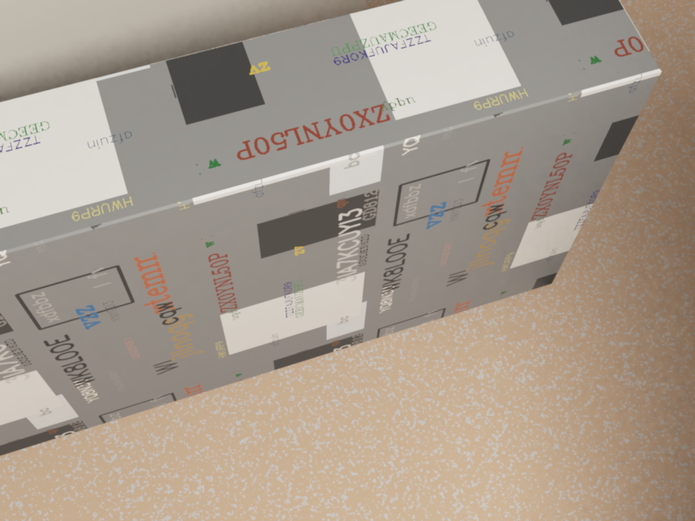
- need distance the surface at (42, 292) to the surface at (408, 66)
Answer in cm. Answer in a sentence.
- The segment joining the surface at (42, 292) and the surface at (408, 66) has a length of 14.5 cm.
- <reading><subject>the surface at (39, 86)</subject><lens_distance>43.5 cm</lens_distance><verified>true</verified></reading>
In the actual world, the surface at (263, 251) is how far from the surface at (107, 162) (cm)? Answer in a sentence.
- The Euclidean distance from the surface at (263, 251) to the surface at (107, 162) measures 6.8 cm.
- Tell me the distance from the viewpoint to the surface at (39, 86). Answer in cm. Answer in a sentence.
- The camera depth at the surface at (39, 86) is 43.5 cm.
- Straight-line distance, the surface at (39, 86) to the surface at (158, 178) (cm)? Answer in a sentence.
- From the surface at (39, 86) to the surface at (158, 178) it is 15.9 cm.
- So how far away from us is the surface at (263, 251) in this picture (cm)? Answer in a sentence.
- The camera is separated from the surface at (263, 251) by 35 cm.
